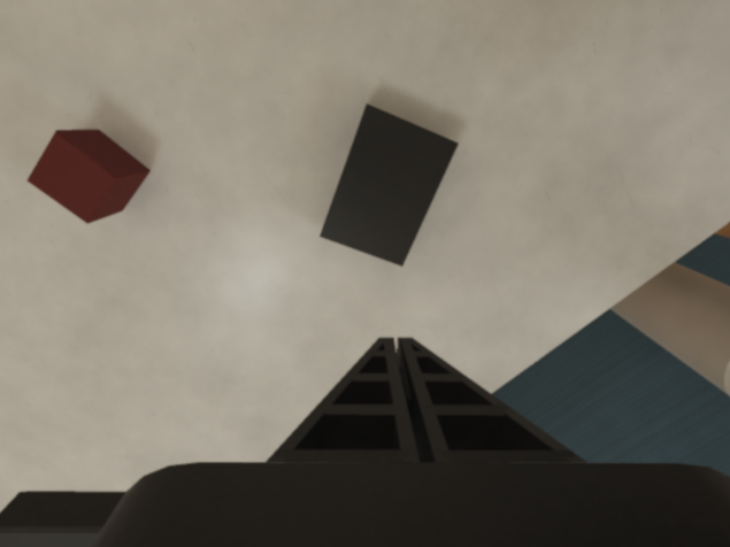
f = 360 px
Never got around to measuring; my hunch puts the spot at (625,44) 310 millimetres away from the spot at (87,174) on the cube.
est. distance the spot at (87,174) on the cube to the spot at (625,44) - 360 millimetres
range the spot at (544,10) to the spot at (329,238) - 204 millimetres
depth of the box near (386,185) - 248 millimetres
